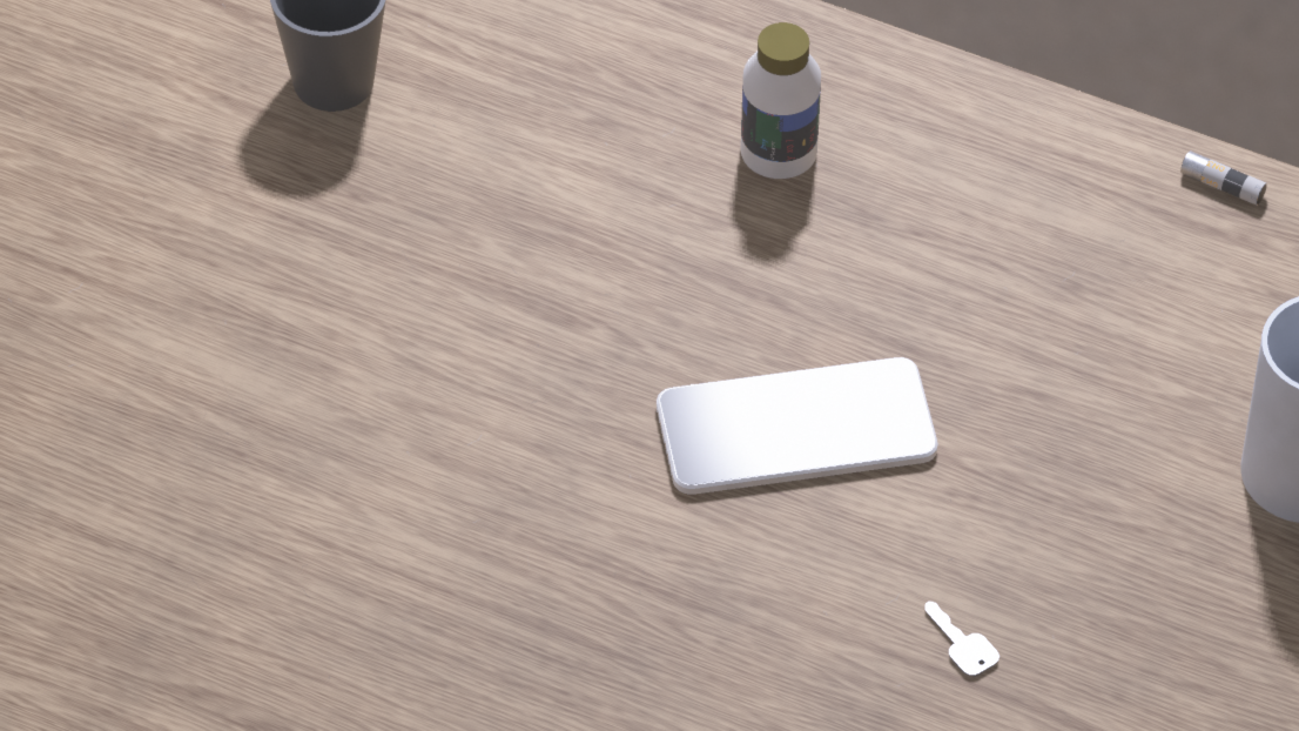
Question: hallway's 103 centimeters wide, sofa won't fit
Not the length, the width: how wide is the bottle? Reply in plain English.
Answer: That'd be about 4 centimeters.

